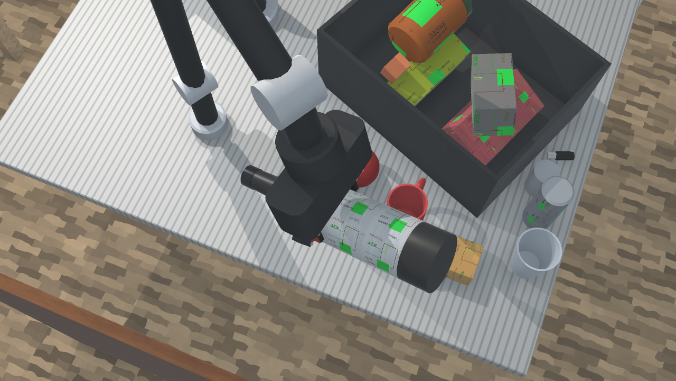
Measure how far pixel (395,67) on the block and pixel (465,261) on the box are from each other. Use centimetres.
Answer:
34.7 centimeters
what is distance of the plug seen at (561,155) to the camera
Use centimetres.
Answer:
129 centimeters
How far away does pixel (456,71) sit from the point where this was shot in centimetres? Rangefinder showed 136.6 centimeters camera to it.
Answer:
136.6 centimeters
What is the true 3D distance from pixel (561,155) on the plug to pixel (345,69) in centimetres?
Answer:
42.7 centimeters
